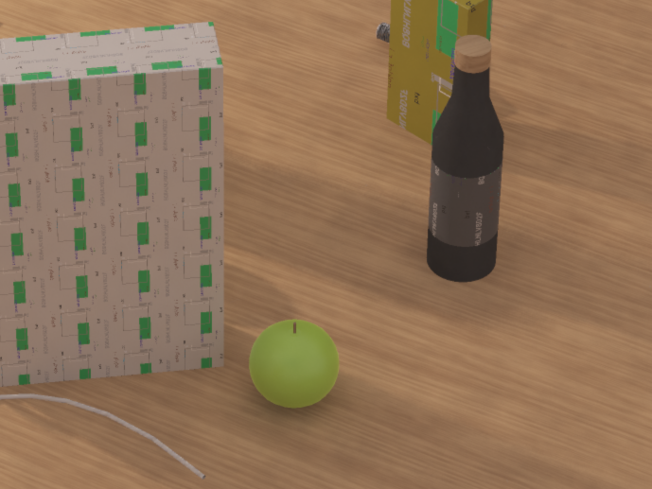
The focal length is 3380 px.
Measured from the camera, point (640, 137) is 3.07 meters away.
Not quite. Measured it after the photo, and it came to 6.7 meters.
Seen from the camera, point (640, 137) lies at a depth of 6.7 meters.
